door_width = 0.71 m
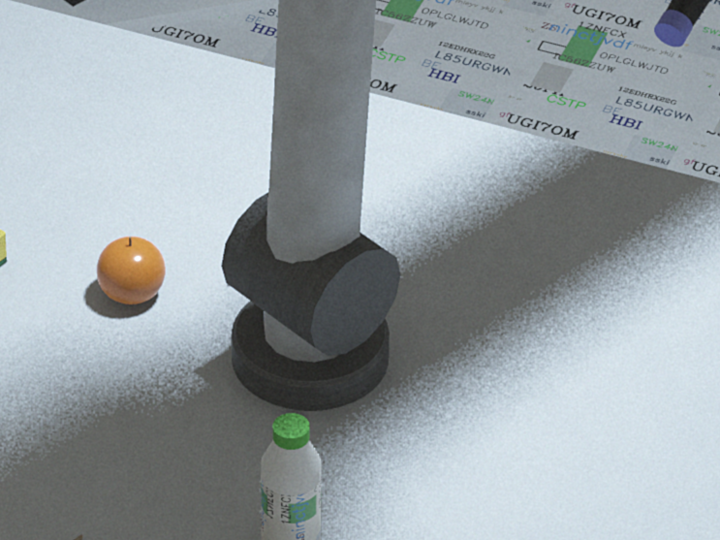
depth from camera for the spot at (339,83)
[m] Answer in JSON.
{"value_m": 3.59}
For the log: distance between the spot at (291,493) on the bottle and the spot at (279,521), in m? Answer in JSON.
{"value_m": 0.03}
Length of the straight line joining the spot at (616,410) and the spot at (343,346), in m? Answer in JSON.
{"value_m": 0.25}
